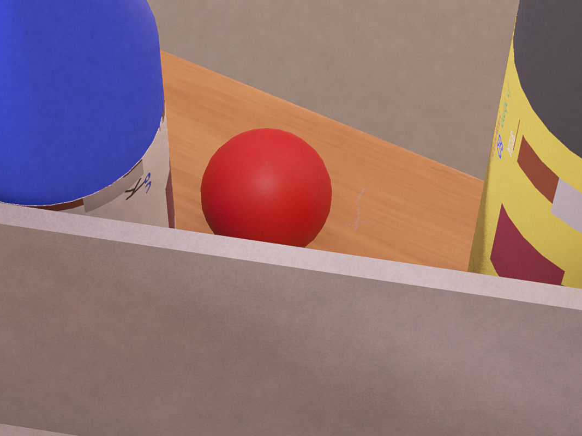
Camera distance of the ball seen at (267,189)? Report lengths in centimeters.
Approx. 51.7 centimetres
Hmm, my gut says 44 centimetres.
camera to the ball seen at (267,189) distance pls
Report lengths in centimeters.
Approx. 51.7 centimetres
